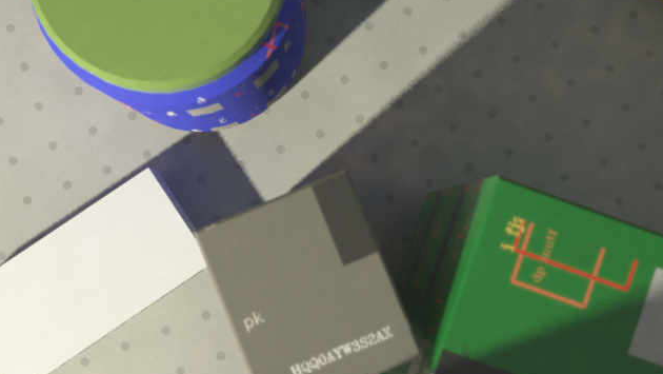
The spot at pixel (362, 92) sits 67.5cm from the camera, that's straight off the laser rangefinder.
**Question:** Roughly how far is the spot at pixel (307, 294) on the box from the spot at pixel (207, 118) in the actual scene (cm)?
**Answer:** 21cm

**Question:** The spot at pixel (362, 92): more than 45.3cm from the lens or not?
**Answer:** yes

